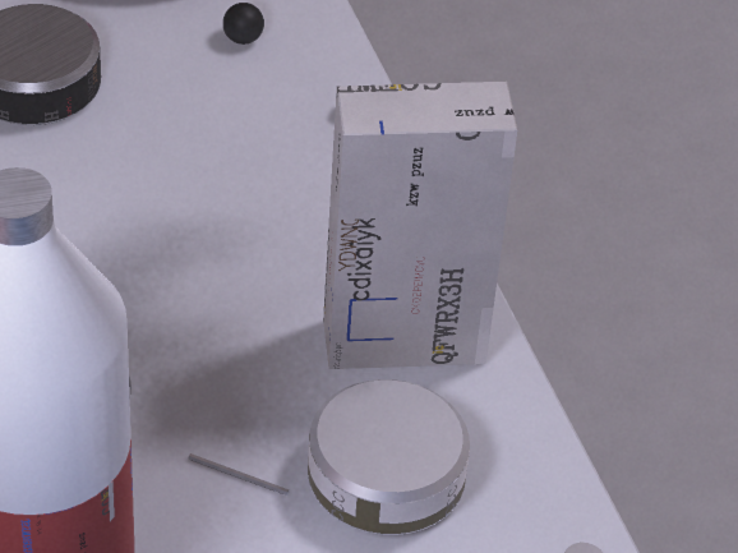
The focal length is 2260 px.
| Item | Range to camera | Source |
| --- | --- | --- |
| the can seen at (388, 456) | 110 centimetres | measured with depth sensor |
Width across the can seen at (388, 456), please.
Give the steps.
Depth = 110.0 cm, as given
Opposite edges: (308, 457), (467, 457)
Span in the image = 467 - 308 = 159 px
Real span = depth · span in the image / focal length = 110.0 · 159 / 2260 = 7.7 cm
